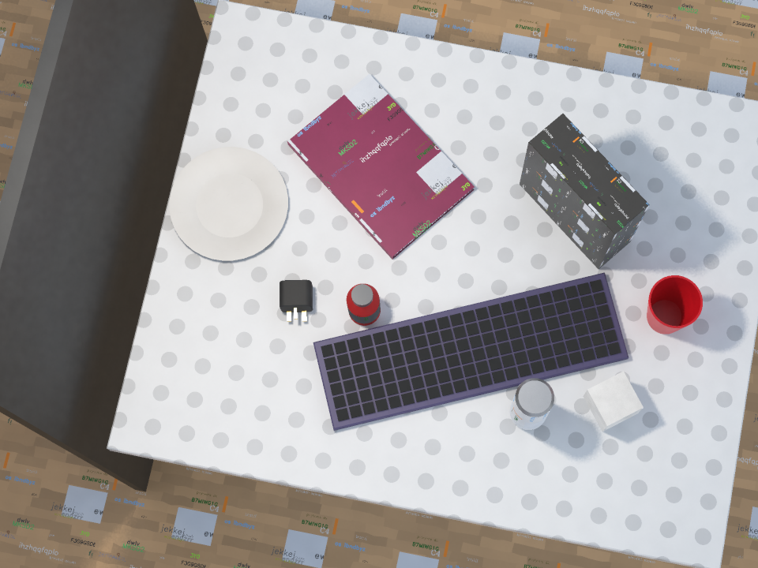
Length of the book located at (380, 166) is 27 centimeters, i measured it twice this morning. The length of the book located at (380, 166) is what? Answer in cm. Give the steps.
Real span ≈ 27.0 cm (given)
So the length is 27.0 cm.
